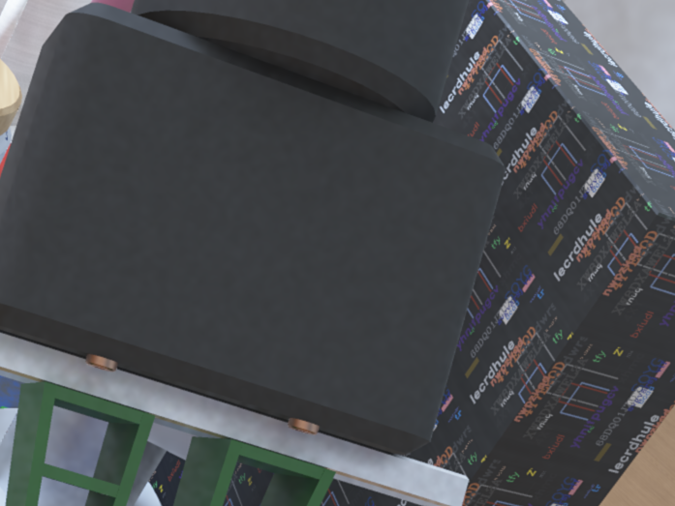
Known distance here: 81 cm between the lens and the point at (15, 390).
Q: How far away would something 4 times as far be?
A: 324 cm
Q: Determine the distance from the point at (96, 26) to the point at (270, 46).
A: About 2.7 cm
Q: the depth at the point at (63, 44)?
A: About 27.5 cm
